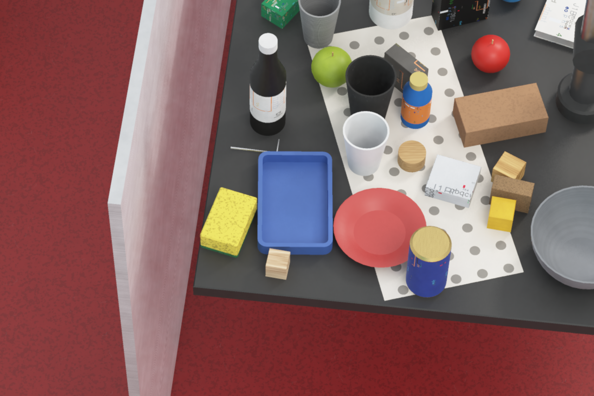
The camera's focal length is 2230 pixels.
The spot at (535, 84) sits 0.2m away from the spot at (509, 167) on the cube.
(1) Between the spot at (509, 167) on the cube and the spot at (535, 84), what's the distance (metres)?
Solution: 0.2m.
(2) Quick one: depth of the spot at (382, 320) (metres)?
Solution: Roughly 5.41m.
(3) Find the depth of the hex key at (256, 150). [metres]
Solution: Roughly 4.39m.
